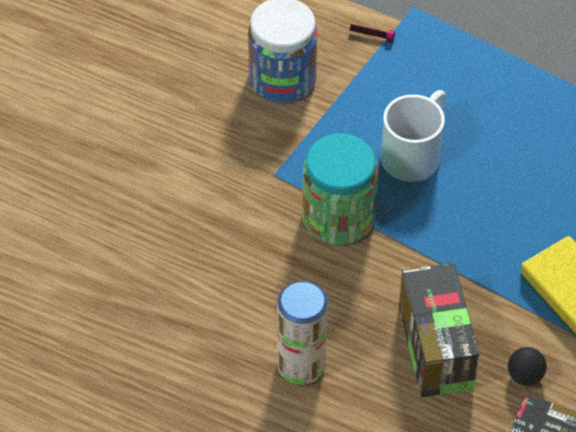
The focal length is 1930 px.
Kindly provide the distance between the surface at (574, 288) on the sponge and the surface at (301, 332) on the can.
0.34 m.

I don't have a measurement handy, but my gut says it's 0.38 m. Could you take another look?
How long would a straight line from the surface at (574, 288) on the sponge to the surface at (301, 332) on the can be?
0.34 m.

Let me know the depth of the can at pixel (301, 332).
2.03 m.

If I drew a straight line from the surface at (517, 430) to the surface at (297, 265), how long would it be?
0.35 m.

